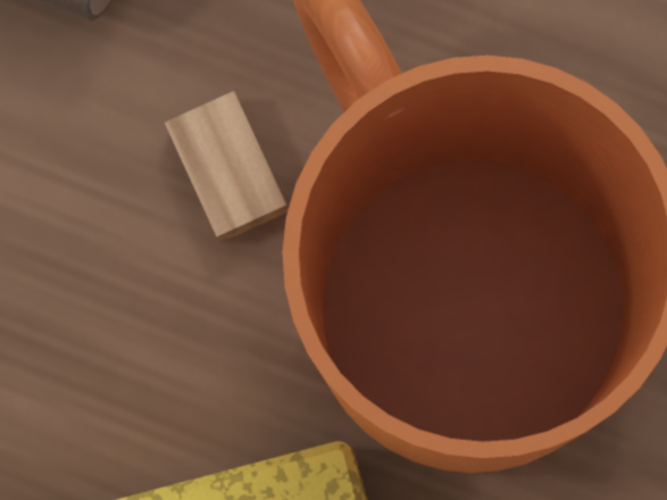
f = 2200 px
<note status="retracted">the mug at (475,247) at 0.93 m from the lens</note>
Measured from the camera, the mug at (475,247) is 0.51 m away.
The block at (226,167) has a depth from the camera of 0.508 m.
